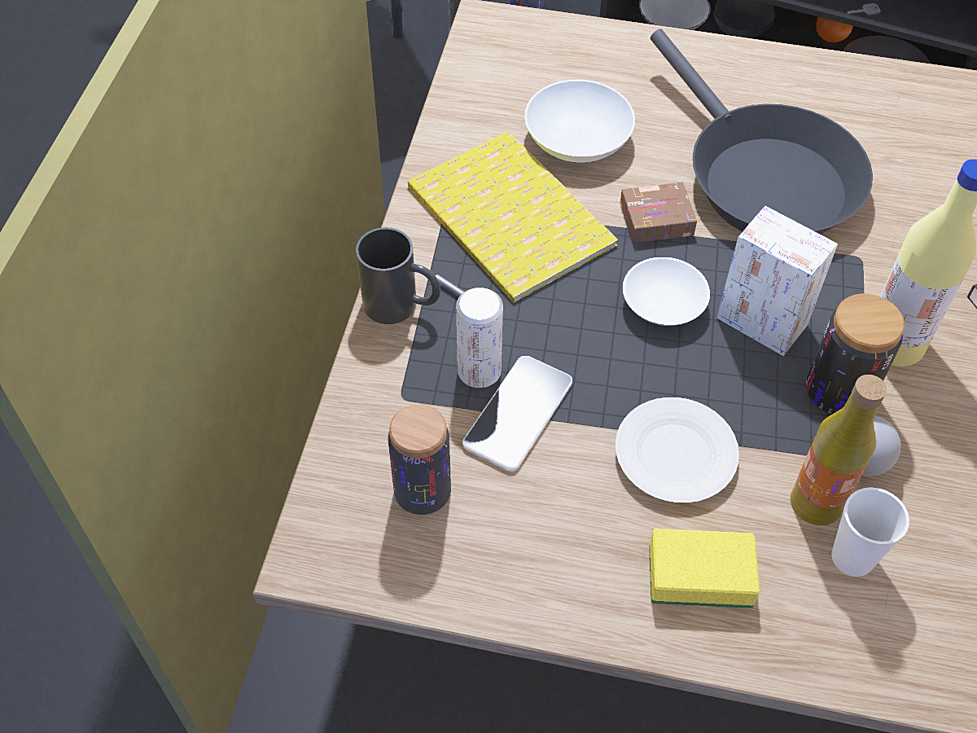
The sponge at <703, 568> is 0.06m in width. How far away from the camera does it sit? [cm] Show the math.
Physical size = 6.0 cm, as given
Edges: (702, 605), (706, 531)
Size in the image = sqrt((706 - 702)**2 + (605 - 531)**2) = 74 px
Focal length ~ 1200 px
Depth = focal length * physical size / size in the image = 1200 * 6.0 / 74 = 97.3 cm
